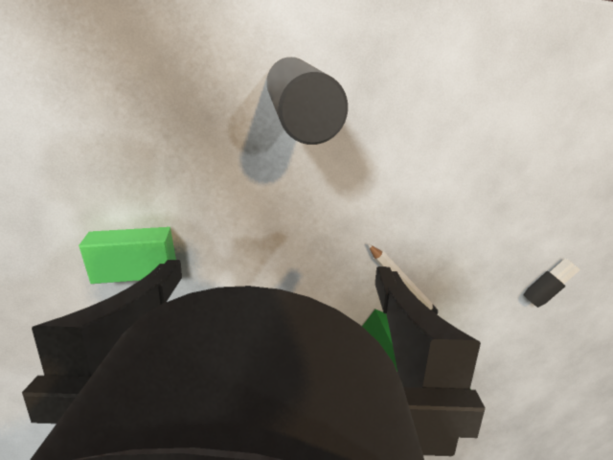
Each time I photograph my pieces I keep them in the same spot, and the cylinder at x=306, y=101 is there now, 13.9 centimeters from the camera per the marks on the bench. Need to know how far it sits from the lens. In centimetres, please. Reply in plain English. The cylinder at x=306, y=101 is at a depth of 13.9 cm.
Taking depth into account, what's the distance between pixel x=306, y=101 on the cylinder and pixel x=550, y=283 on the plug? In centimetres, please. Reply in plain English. The Euclidean distance from pixel x=306, y=101 on the cylinder to pixel x=550, y=283 on the plug measures 24.9 cm.
